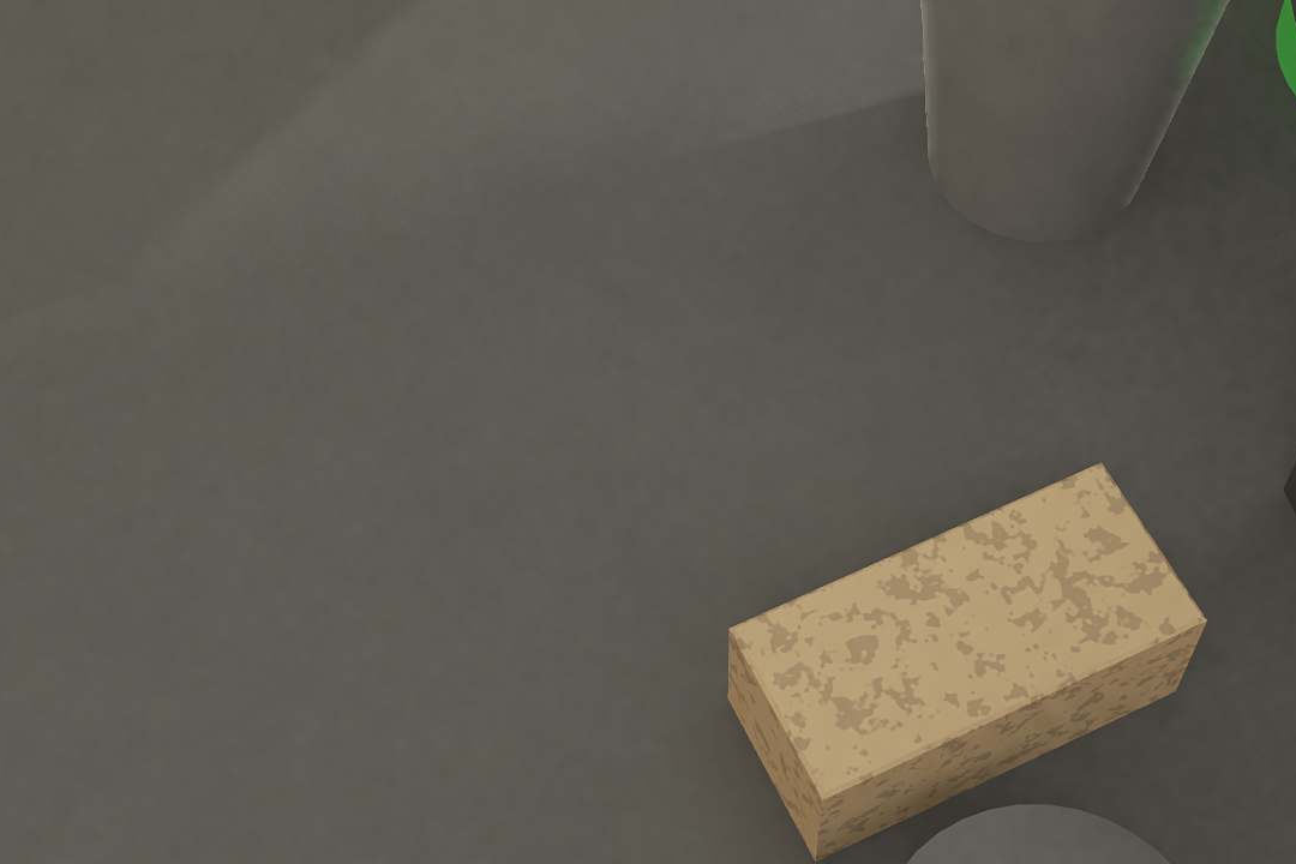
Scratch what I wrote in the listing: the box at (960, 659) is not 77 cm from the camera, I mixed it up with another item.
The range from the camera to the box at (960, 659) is 38.2 cm.
